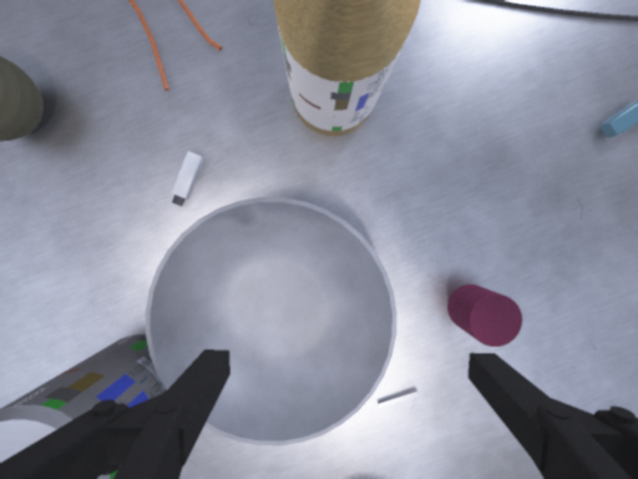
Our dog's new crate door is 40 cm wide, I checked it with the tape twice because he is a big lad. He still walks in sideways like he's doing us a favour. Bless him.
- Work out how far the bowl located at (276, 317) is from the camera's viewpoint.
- 26 cm
